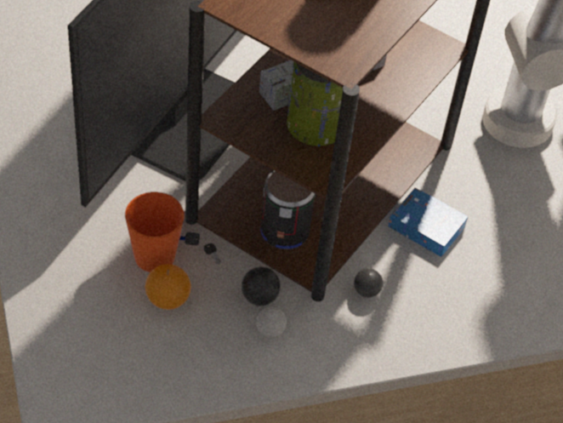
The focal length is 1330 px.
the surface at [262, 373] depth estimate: 1.9 m
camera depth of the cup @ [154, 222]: 2 m
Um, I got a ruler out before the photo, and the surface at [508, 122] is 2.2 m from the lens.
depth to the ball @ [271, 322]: 1.9 m
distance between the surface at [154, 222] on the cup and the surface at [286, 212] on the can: 0.2 m
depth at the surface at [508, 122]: 2.2 m
